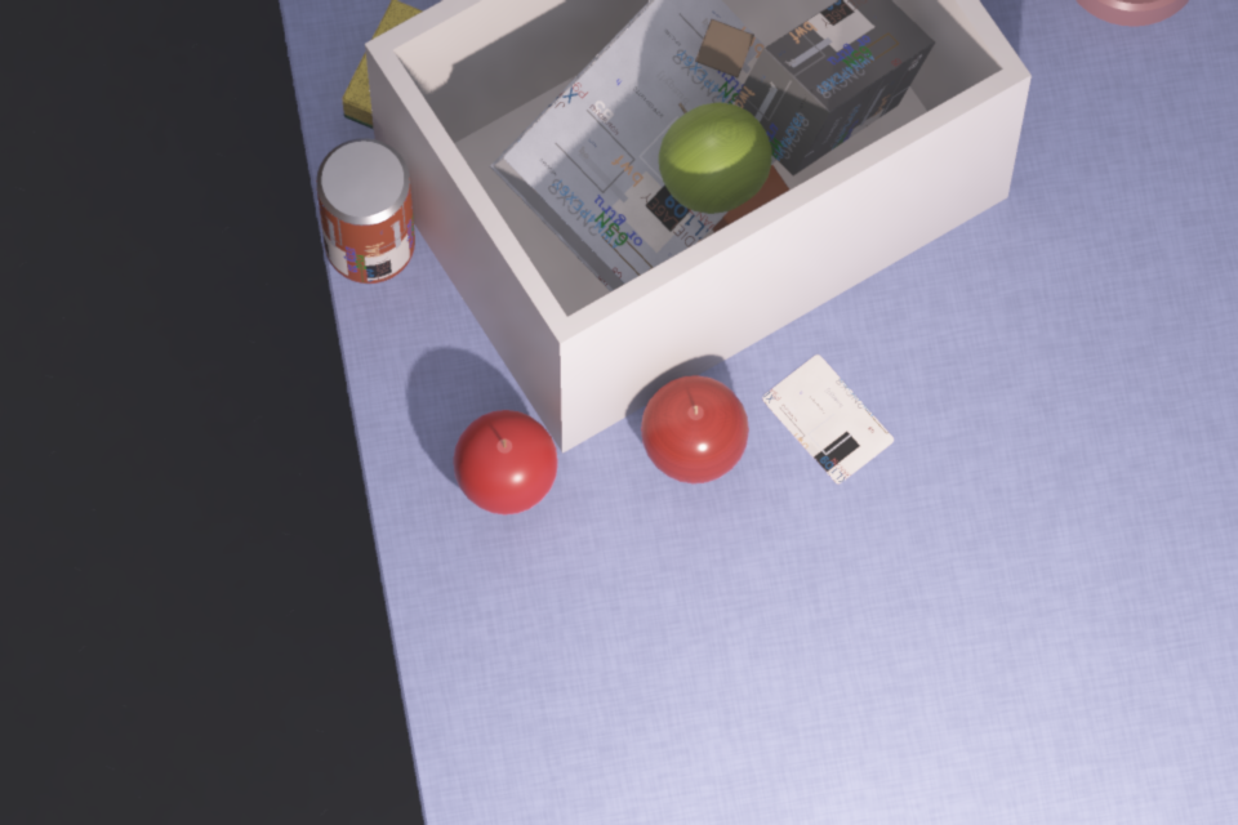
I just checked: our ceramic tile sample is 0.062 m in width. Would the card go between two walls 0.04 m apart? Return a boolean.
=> False
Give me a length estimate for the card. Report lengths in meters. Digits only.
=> 0.08
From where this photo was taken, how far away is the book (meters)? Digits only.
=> 3.63
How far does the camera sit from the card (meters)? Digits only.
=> 3.72
